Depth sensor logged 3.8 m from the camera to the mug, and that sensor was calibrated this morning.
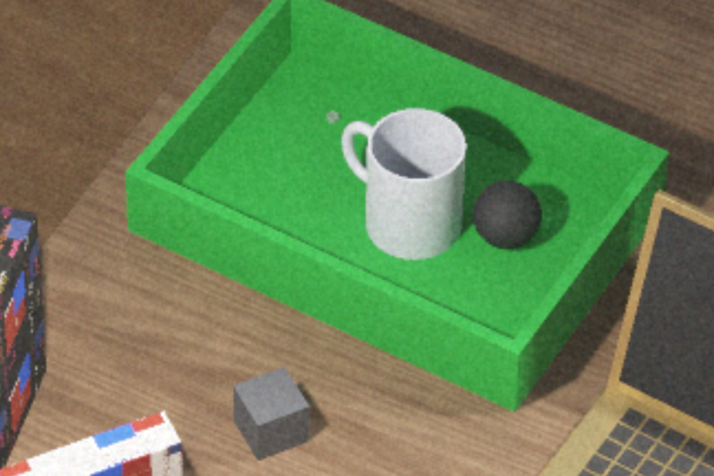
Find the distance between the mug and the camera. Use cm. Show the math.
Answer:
Depth ≈ 380.0 cm (as stated)
There's nothing to calculate: the depth is 380.0 cm.
